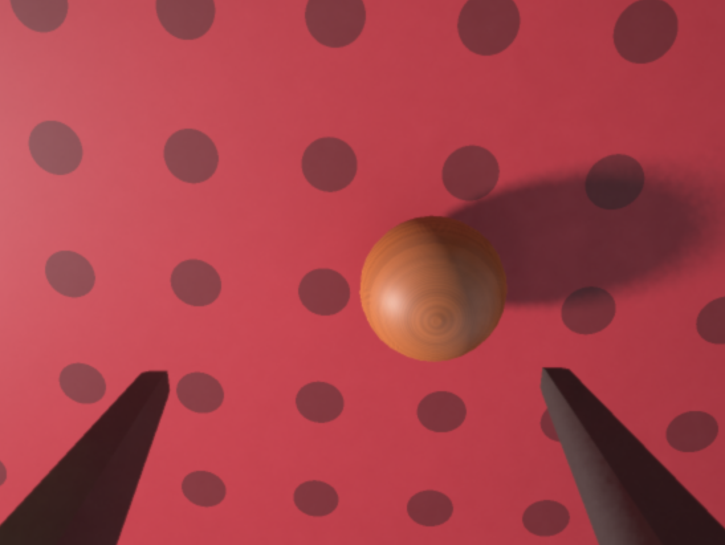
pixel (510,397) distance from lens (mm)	223
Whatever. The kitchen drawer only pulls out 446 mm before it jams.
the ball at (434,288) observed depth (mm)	168
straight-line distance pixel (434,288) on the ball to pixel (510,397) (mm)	73
